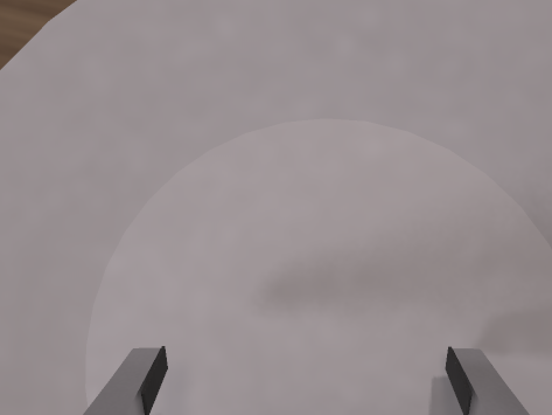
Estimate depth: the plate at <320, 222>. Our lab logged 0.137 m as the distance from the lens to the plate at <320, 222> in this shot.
0.137 m
